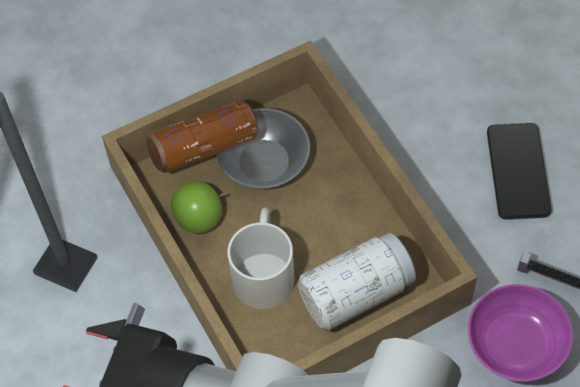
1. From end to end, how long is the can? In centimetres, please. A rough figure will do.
I make the can about 14 cm.
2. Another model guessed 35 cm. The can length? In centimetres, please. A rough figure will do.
Roughly 14 cm.
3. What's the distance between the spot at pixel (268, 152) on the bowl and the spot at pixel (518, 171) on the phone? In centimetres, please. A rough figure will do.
33 cm or so.
